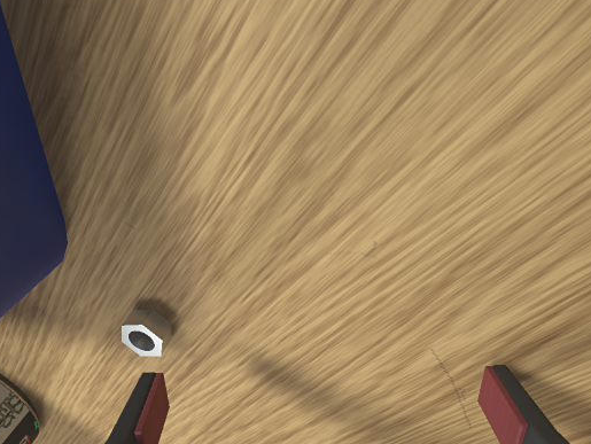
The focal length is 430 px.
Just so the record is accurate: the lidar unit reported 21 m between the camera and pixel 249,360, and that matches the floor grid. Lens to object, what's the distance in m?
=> I think there's been a mix-up: it looks like 0.162 m, not 21 m.
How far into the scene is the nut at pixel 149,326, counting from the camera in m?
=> Around 0.154 m.
